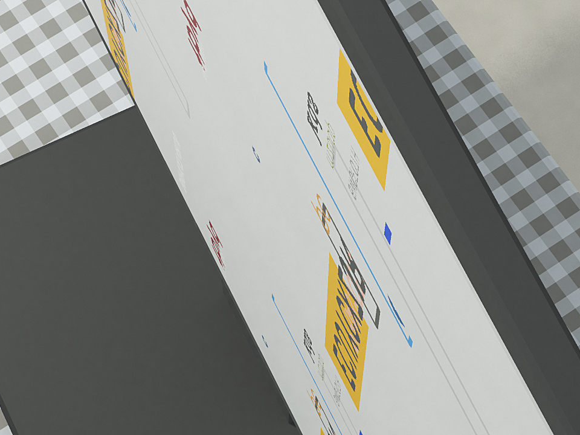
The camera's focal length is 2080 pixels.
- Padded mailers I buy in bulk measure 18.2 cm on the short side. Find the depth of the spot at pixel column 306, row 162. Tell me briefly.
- The spot at pixel column 306, row 162 sits about 41.4 cm away.
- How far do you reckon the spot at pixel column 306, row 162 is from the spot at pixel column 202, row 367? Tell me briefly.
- They're about 34.5 cm apart.
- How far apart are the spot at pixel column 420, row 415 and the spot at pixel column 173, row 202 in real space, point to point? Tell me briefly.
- They're about 36.5 cm apart.
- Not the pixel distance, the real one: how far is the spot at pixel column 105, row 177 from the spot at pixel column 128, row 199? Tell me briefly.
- Around 1.2 cm.
